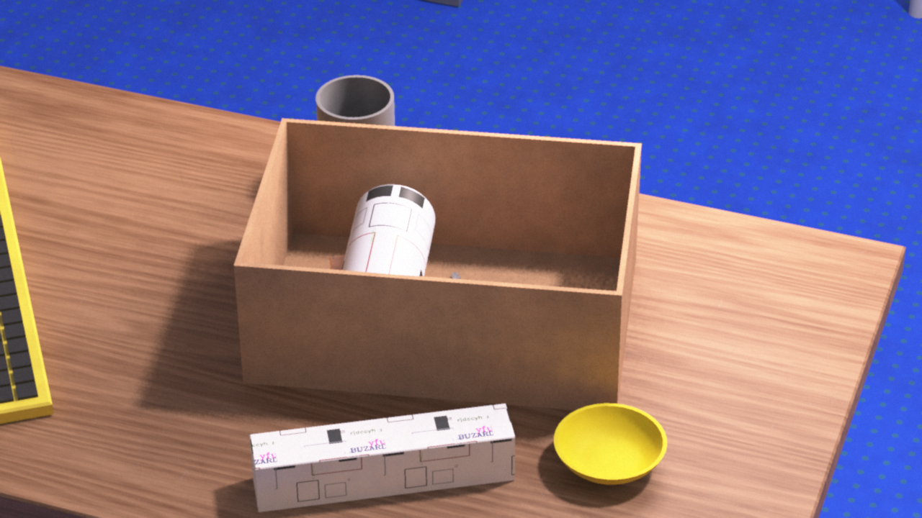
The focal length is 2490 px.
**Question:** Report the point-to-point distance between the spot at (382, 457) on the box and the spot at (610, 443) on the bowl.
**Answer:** 0.6 feet

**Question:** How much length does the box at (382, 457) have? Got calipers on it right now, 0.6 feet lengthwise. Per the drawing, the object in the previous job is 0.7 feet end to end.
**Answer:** 0.6 feet

